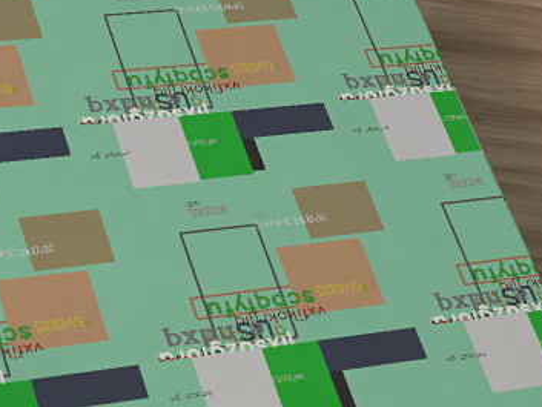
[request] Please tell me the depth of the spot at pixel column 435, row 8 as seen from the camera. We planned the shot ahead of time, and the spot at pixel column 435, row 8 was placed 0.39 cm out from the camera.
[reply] About 50.6 cm, going by the photo. Is 0.39 cm a typo?
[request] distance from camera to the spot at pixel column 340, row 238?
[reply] Roughly 43.3 cm.
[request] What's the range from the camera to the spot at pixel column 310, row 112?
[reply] Its depth is about 45.2 cm.
